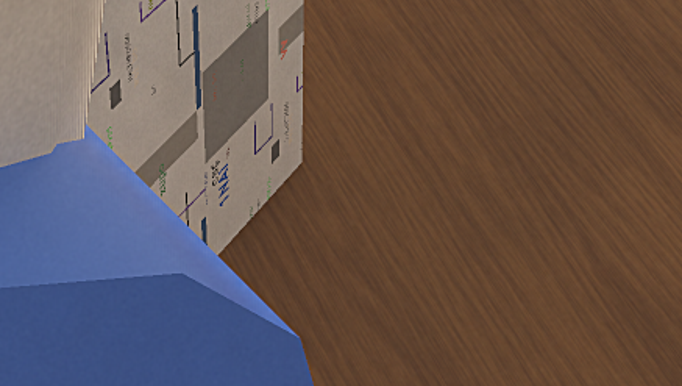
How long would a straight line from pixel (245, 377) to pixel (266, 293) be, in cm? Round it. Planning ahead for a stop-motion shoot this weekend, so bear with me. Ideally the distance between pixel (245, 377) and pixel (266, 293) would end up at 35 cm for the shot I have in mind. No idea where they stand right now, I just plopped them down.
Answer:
A straight line from pixel (245, 377) to pixel (266, 293) would be 28 cm long.
